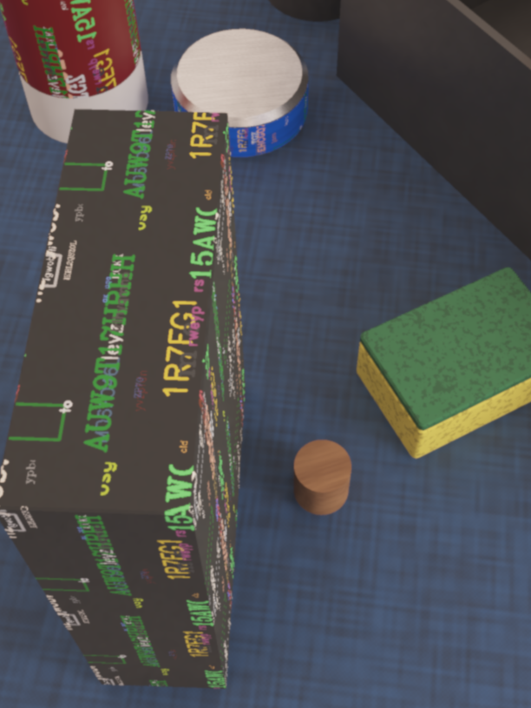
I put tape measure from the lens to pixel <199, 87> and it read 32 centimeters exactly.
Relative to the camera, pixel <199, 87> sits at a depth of 32 centimeters.
